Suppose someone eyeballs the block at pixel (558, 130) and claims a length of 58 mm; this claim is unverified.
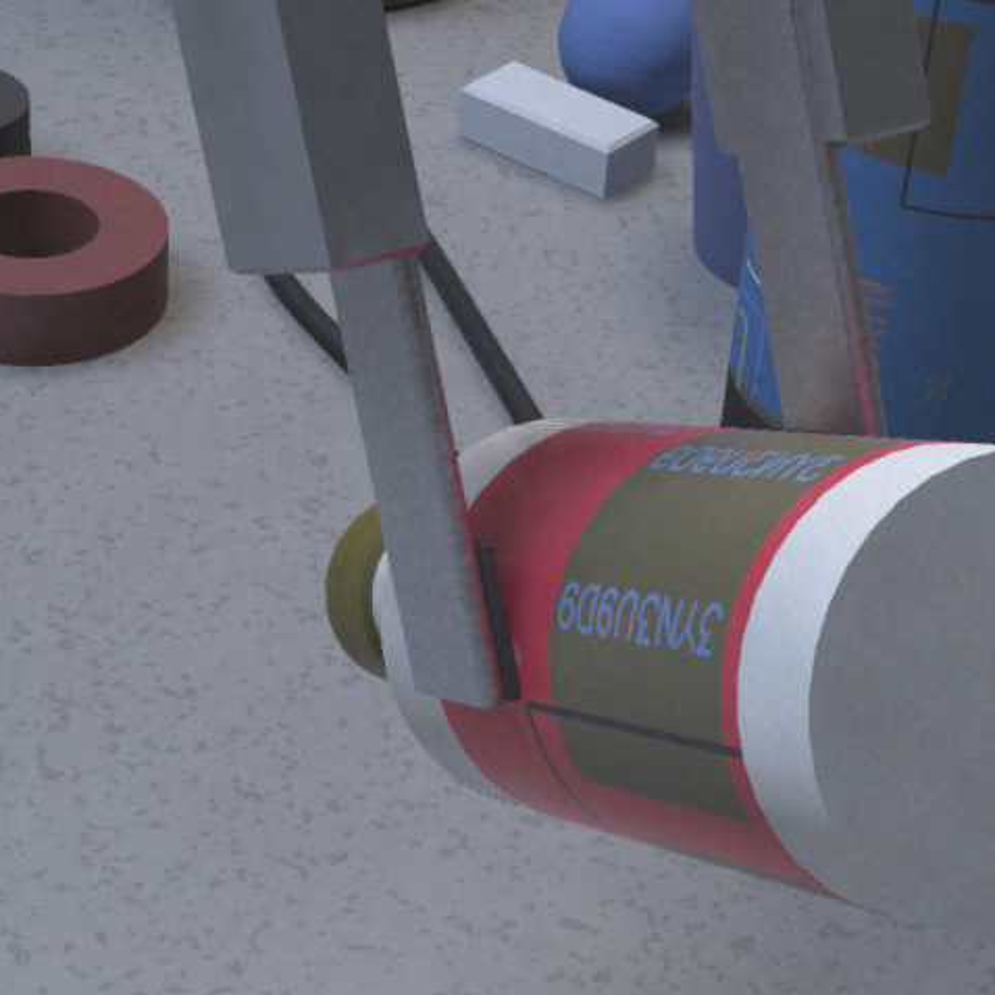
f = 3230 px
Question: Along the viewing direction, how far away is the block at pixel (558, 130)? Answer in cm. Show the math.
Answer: Physical span ≈ 5.3 cm
Endpoints: (463, 90), (650, 170)
Apparent span = √((650 − 463)² + (170 − 90)²) = 203 px
Depth = focal length × physical span ÷ apparent span = 3230 × 5.3 ÷ 203 = 84.3 cm
